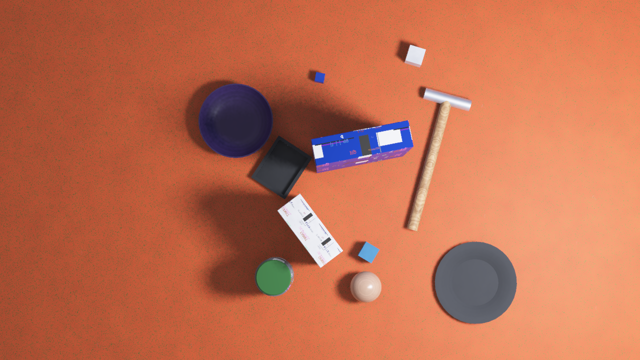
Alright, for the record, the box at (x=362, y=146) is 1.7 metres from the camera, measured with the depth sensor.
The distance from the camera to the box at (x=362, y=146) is 1.7 metres.
